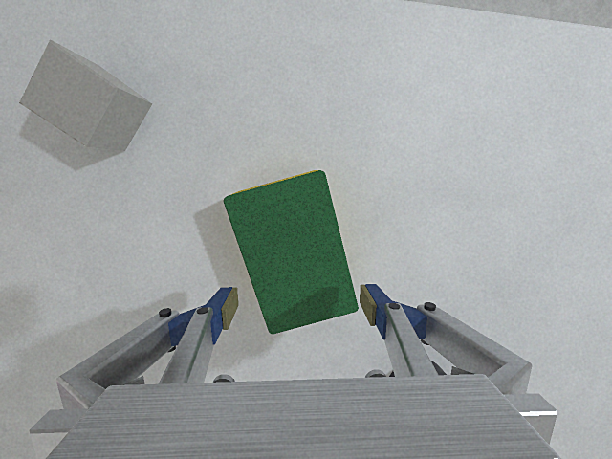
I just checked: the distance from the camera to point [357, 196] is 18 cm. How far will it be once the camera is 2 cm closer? 16 cm
